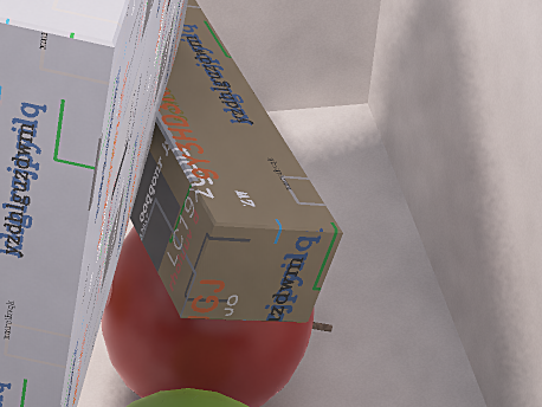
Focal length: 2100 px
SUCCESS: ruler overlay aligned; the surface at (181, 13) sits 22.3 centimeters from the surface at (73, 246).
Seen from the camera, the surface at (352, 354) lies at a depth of 76.5 centimeters.
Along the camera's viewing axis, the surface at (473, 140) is 73.7 centimeters out.
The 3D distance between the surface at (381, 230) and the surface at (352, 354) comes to 7 centimeters.
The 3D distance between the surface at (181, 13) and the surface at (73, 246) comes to 22.3 centimeters.
